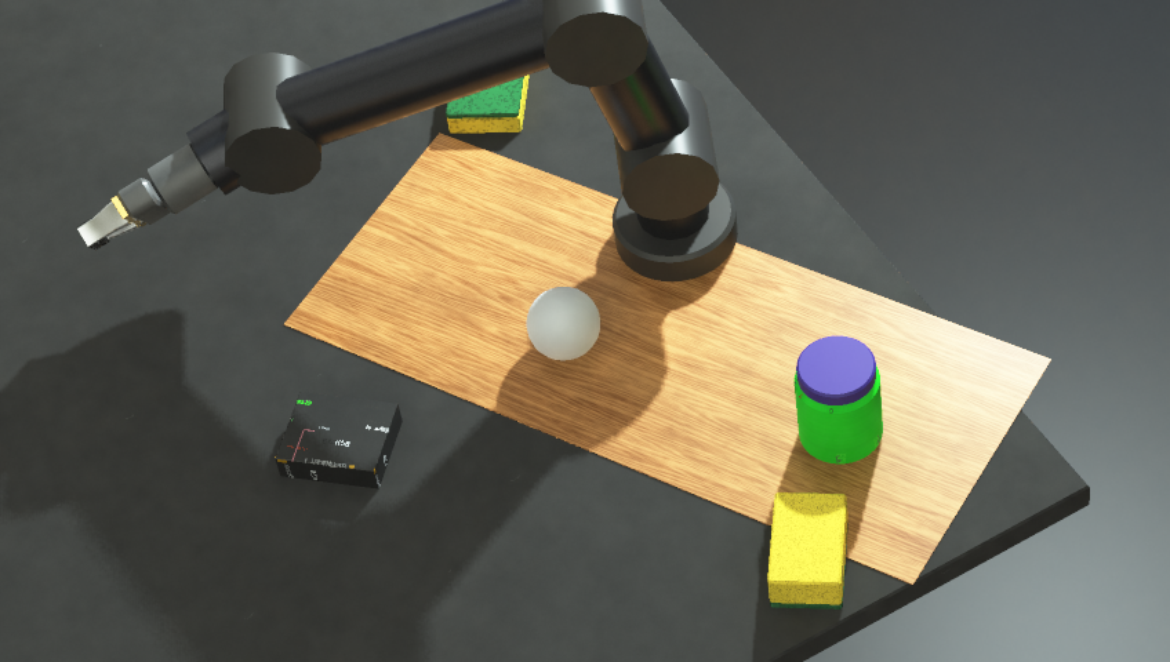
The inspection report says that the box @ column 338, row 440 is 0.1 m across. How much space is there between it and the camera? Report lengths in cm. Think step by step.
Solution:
Actual size ≈ 10.0 cm (as stated)
Opposite edges: (286, 433), (392, 446)
Apparent size = √((392 − 286)² + (446 − 433)²) = 107 px
Focal length ≈ 2850 px
Distance from the camera = focal length × actual size ÷ apparent size = 2850 × 10.0 ÷ 107 = 266.4 cm
